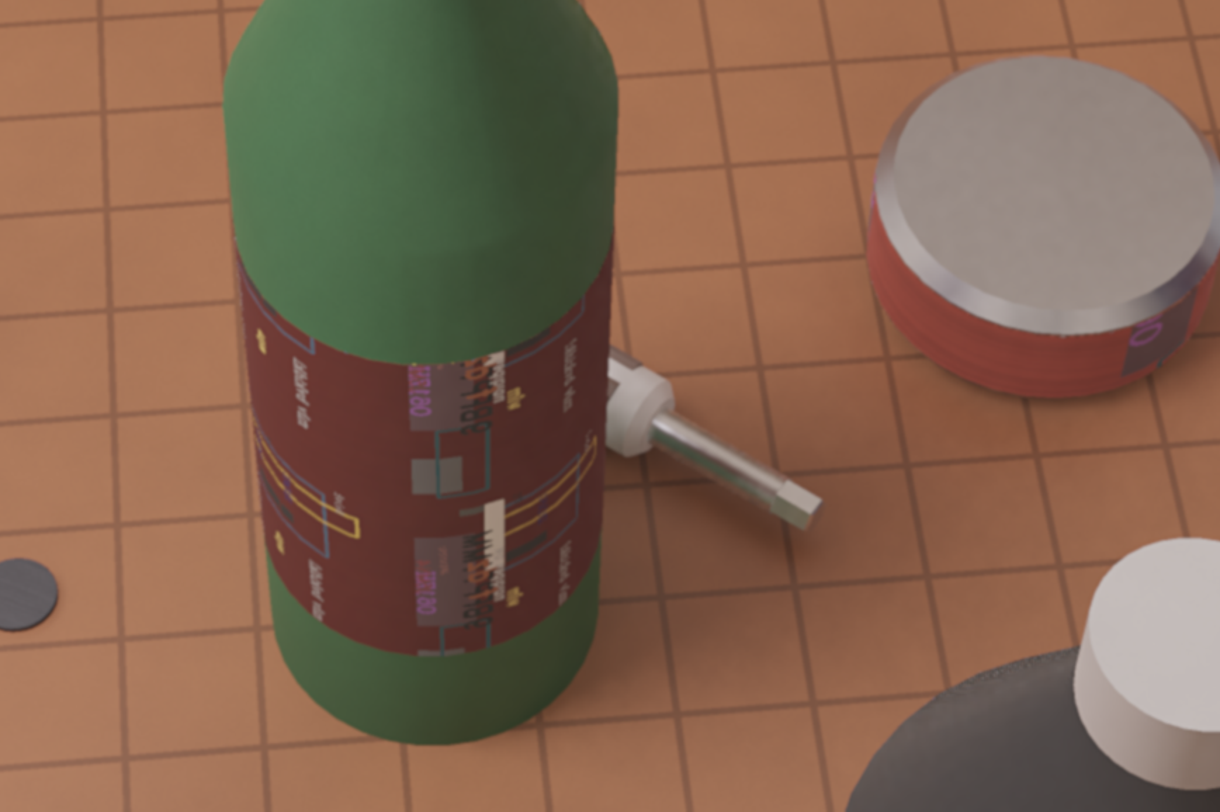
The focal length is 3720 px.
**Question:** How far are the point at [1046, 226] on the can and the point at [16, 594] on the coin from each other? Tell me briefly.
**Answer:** 25.7 cm

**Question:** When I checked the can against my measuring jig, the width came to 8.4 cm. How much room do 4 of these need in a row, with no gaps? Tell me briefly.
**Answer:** Going by the figure you gave, it's 33.6 cm.

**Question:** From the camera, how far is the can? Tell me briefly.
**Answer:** 89.6 cm.

